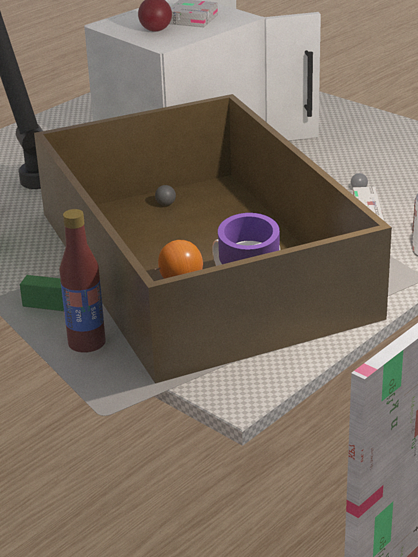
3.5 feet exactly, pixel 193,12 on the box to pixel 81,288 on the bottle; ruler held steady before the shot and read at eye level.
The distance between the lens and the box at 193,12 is 10.4 feet.
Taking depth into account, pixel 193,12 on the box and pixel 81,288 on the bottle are 3.5 feet apart.
